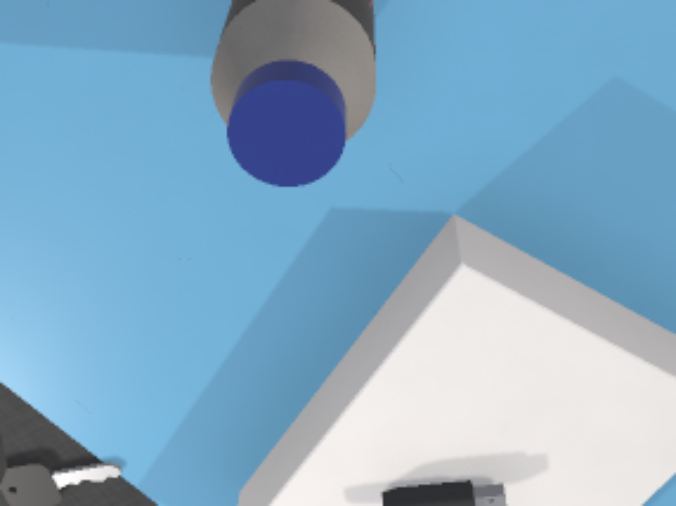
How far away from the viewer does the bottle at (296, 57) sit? around 10.4 in
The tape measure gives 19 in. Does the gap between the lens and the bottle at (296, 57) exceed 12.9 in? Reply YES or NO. YES
